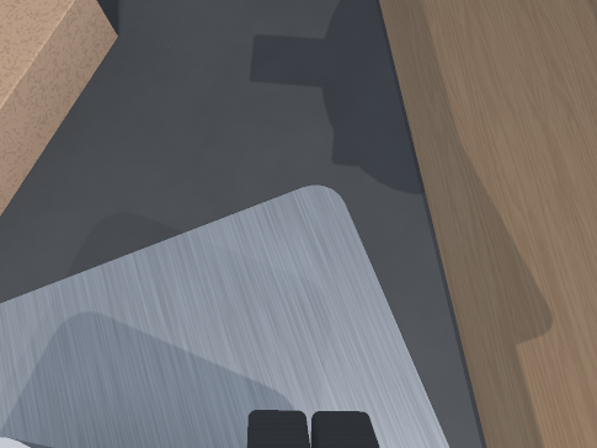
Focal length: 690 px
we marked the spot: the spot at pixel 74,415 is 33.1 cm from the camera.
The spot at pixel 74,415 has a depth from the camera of 33.1 cm.
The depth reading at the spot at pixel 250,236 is 35.5 cm.
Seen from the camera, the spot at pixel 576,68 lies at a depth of 152 cm.
